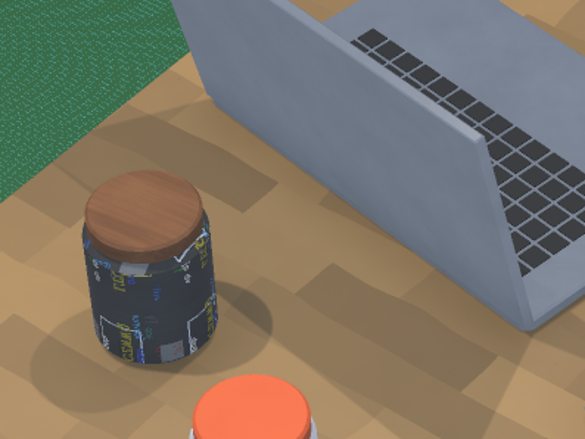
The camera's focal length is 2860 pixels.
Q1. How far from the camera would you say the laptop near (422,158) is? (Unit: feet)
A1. around 6 ft

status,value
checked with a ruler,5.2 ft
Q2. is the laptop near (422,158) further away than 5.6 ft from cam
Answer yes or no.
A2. no

